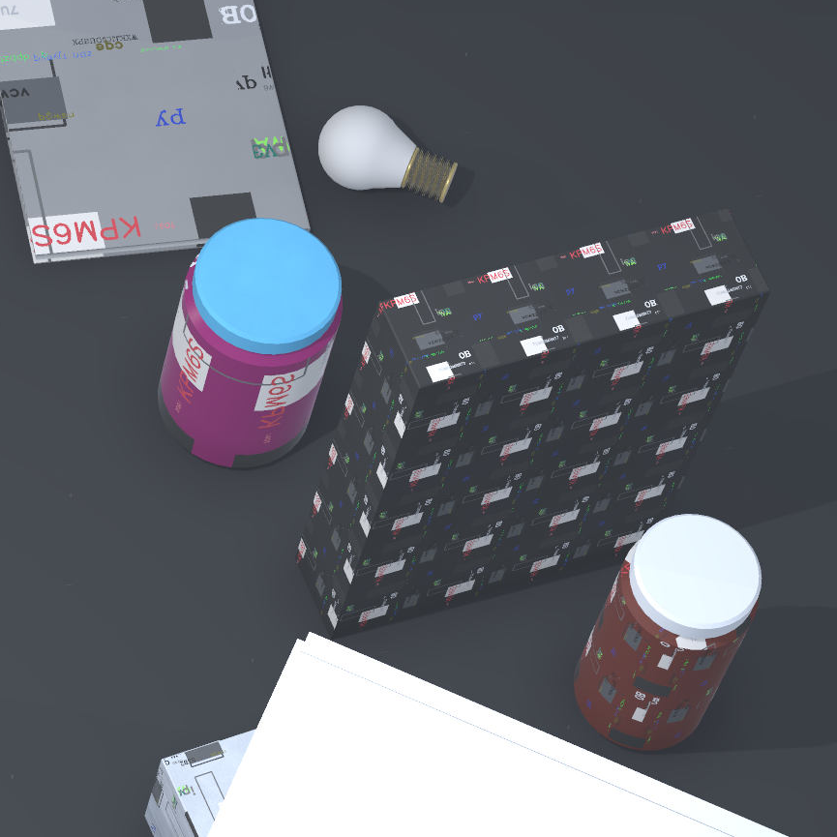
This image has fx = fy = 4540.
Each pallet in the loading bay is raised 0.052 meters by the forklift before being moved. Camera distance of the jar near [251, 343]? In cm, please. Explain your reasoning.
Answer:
Physical span ≈ 8.6 cm
Edge pixels: (174, 322), (326, 362)
Span in the image = √((326 − 174)² + (362 − 322)²) = 157 px
Depth = focal length × physical span / span in the image = 4540 × 8.6 / 157 = 248.7 cm
